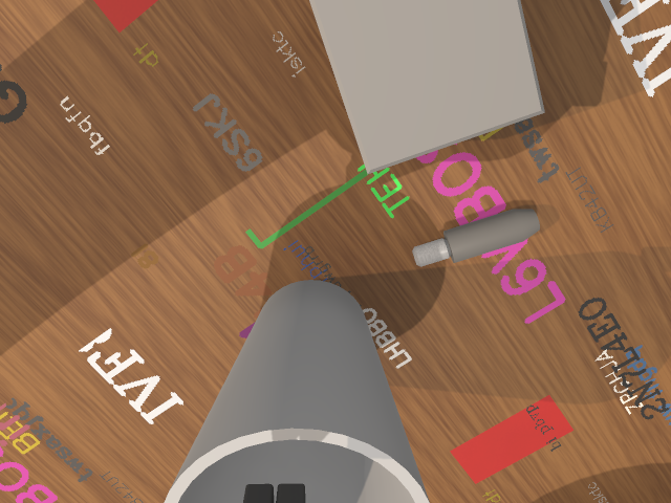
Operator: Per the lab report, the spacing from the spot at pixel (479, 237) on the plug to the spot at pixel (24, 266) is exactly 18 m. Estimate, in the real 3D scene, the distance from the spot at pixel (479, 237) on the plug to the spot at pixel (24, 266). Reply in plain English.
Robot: I think there's been a mix-up: it looks like 18.2 cm, not 18 m.
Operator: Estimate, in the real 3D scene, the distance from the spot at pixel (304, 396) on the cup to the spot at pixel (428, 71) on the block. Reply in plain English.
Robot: That's roughly 9.2 cm.
